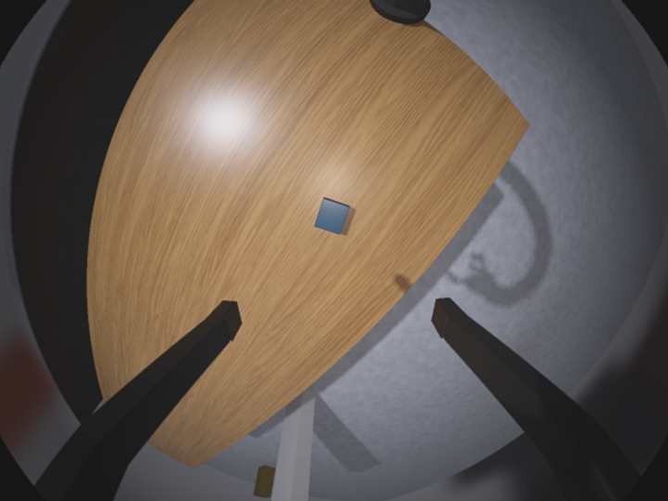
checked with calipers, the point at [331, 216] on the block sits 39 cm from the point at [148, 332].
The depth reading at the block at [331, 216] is 24.1 cm.
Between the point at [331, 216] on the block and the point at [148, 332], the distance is 39 cm.
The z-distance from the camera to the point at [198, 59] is 18.8 cm.
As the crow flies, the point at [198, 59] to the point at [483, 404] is 223.5 cm.
